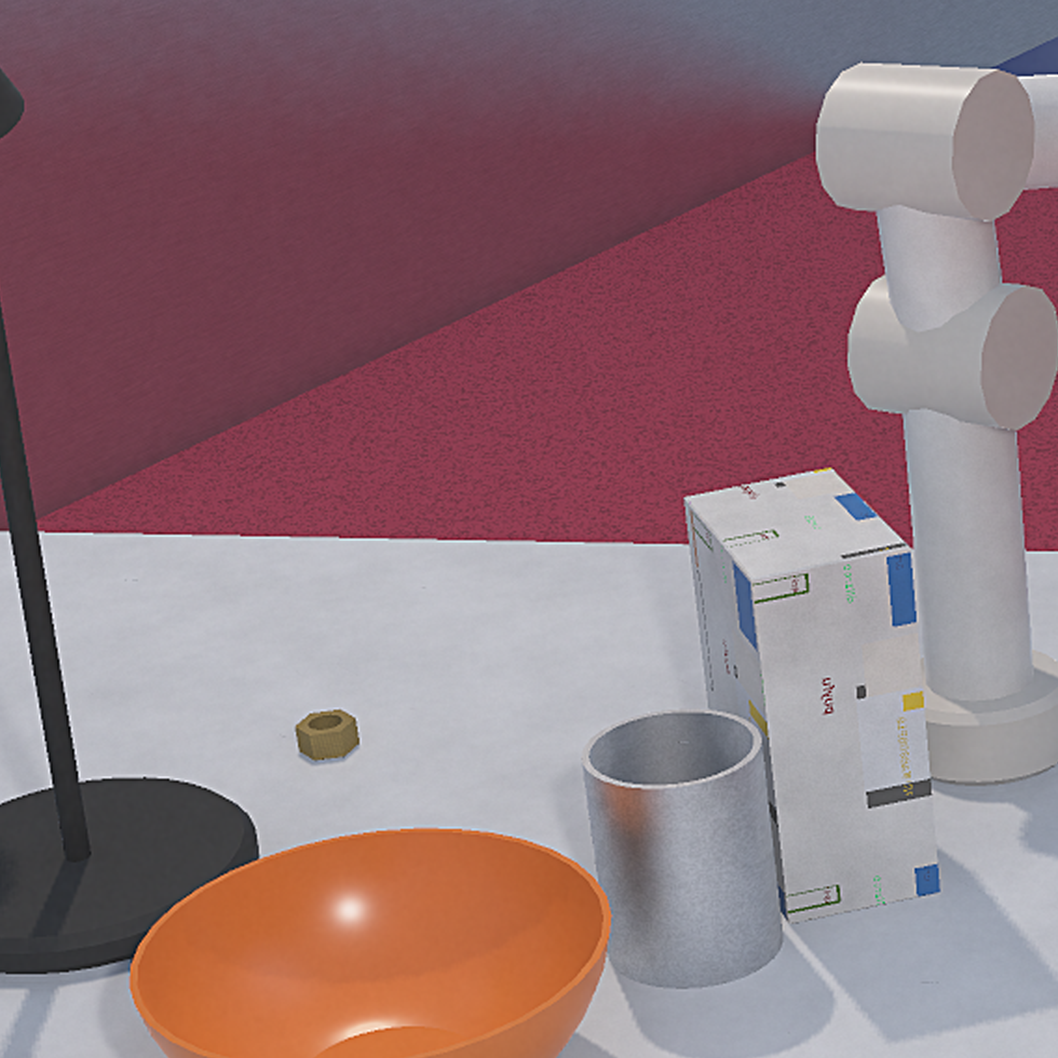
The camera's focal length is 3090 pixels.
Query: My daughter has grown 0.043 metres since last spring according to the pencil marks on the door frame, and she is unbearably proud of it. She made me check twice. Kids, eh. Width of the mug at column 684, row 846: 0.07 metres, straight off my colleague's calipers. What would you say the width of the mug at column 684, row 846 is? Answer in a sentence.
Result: Width-wise, the mug at column 684, row 846 comes in at 0.07 metres.
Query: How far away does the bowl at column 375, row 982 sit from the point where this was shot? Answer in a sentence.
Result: The range from the camera to the bowl at column 375, row 982 is 1.24 metres.
